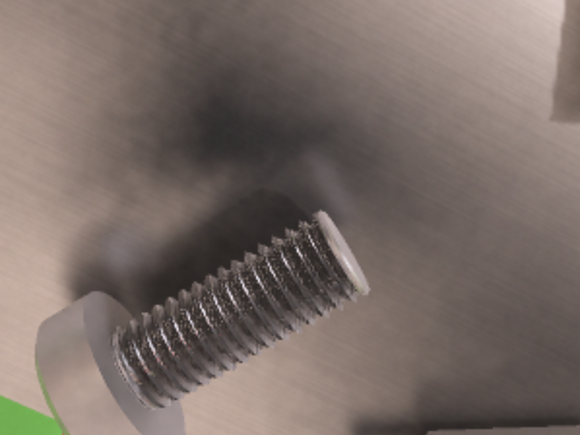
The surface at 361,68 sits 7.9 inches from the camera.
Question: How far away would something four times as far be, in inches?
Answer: 31.6 inches

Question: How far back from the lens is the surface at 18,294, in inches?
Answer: around 8.4 inches

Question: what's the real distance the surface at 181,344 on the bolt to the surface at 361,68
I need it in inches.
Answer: around 2.7 inches

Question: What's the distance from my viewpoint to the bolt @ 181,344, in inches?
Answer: around 7.4 inches

